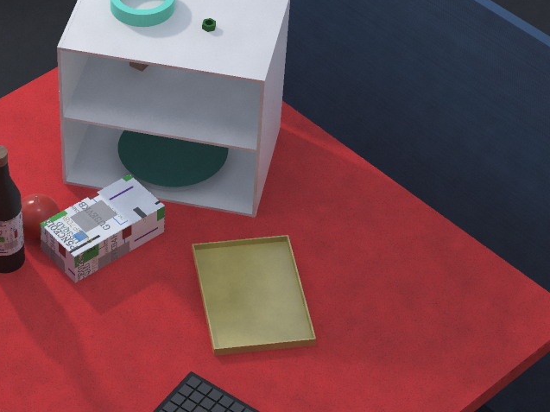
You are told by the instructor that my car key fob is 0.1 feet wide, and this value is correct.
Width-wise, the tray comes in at 0.5 feet.
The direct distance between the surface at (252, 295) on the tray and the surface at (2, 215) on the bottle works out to 1.3 feet.
